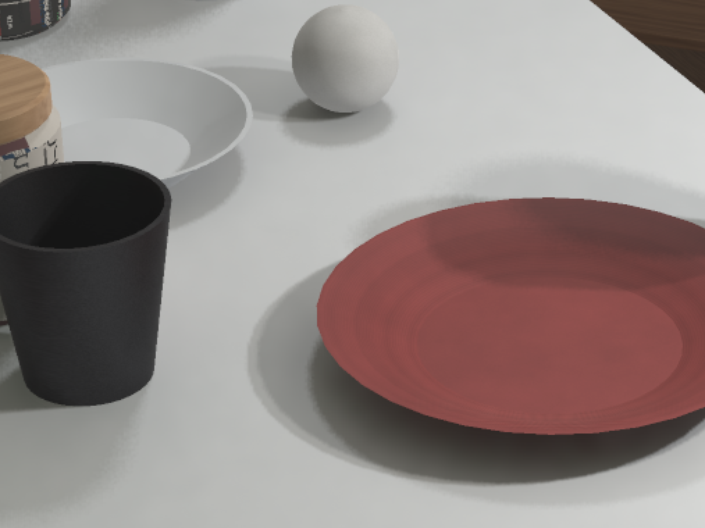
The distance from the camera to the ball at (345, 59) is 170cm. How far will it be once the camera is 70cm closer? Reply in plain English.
That would be 100cm.

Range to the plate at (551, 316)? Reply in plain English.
It's 150.9cm away.

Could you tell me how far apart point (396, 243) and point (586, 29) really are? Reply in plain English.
Straight line: 35.4cm.

